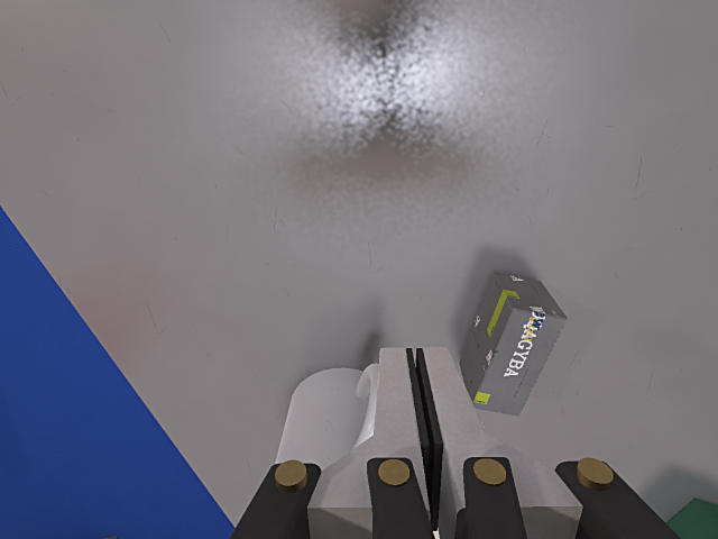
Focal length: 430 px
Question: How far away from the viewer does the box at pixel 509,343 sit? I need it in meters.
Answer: 0.229 m

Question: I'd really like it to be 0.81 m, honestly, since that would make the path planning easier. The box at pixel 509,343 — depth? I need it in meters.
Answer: 0.229 m

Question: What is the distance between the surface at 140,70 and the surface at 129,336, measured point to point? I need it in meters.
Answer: 0.171 m

